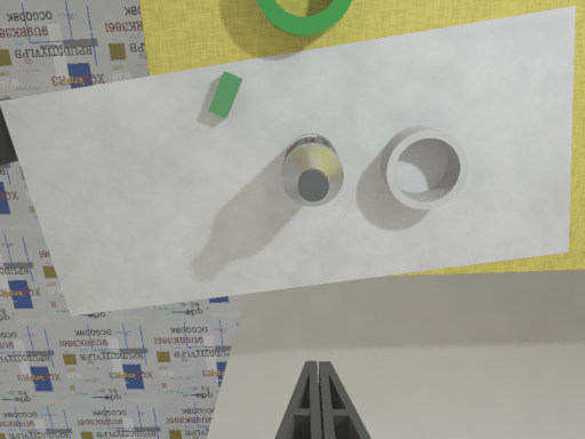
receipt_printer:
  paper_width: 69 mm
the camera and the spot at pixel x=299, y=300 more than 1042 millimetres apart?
Yes.
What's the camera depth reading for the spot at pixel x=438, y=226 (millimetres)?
597
